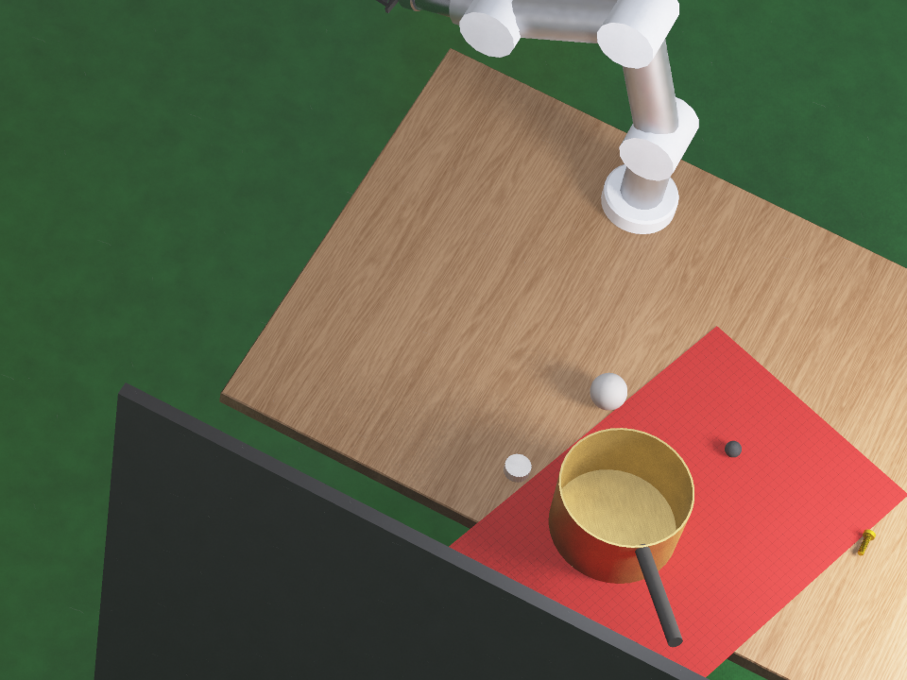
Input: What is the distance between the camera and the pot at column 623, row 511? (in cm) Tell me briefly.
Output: The camera is separated from the pot at column 623, row 511 by 466 centimeters.
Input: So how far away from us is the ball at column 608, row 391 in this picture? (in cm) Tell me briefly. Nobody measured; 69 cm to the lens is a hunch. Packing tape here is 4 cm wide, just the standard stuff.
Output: The camera is separated from the ball at column 608, row 391 by 472 centimeters.
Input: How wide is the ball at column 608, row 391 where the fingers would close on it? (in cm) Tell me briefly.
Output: The ball at column 608, row 391 measures 6 centimeters across.
